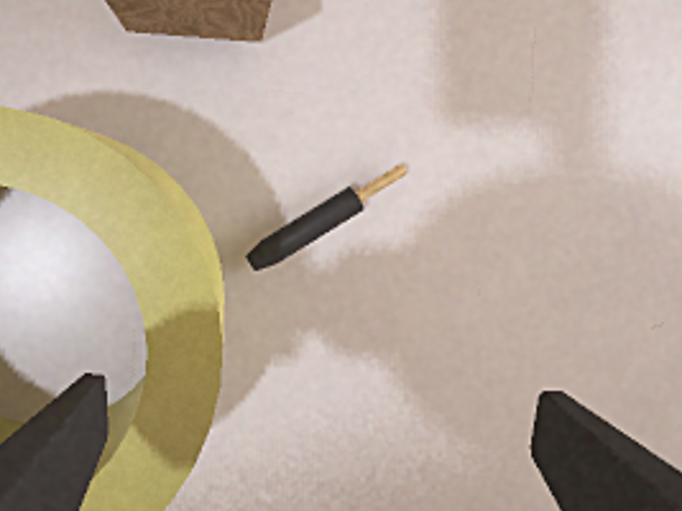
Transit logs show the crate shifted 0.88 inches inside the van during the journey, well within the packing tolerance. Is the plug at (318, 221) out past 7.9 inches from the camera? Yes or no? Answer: no
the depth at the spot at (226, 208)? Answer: 6.1 inches
